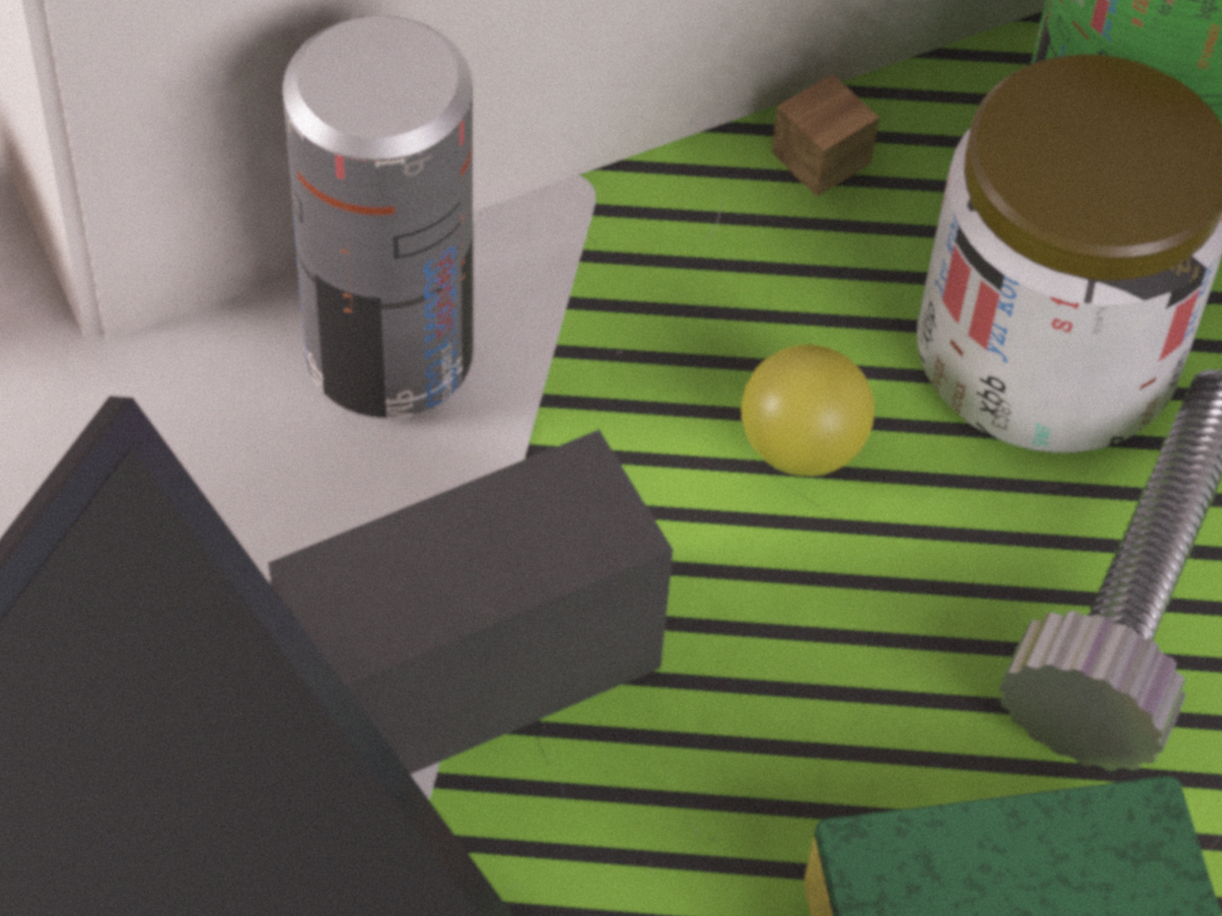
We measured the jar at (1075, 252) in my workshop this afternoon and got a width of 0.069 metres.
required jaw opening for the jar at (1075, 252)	0.069 metres
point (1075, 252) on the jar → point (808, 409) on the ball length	0.081 metres
